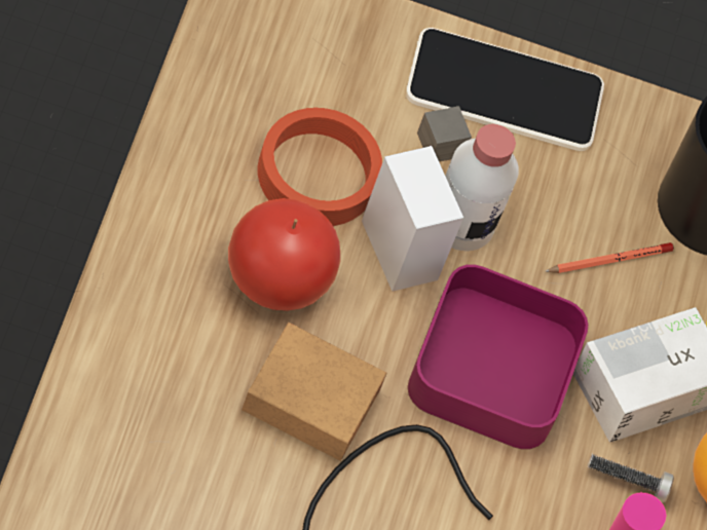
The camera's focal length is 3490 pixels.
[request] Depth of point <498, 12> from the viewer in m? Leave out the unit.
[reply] 3.93
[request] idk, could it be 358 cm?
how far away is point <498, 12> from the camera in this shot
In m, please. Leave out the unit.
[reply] 3.93
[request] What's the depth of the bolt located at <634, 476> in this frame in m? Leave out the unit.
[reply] 2.59
